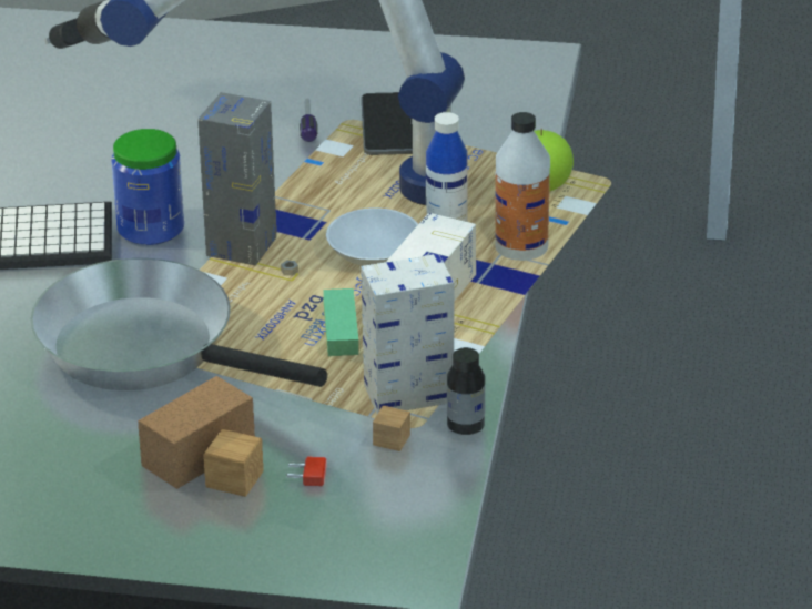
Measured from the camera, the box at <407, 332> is 9.9 feet away.
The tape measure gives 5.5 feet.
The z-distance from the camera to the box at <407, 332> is 5.5 feet.
